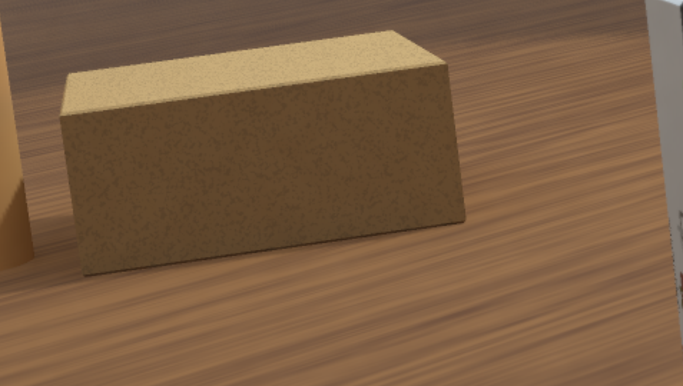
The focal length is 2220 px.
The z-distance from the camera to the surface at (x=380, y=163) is 61.6 cm.
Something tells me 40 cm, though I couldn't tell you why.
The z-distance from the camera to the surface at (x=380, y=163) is 61.6 cm.
